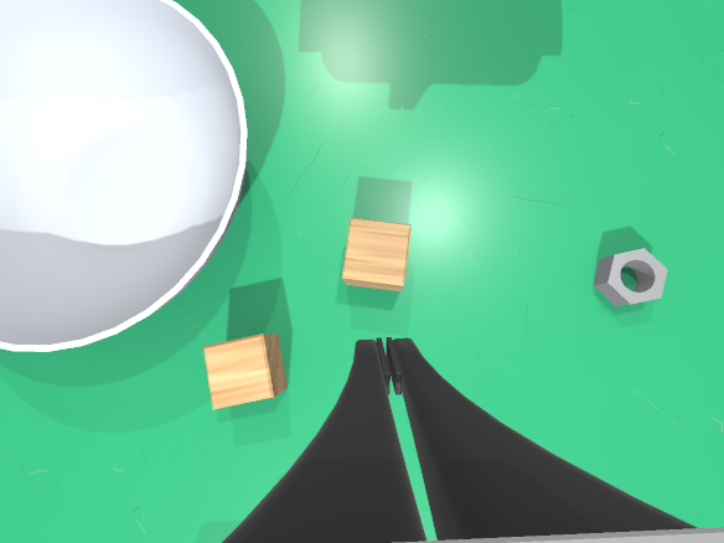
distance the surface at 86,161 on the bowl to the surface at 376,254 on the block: 7.4 inches
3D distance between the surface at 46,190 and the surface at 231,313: 5.3 inches
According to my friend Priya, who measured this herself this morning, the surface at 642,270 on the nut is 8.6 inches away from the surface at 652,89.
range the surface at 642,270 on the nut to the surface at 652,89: 8.6 inches
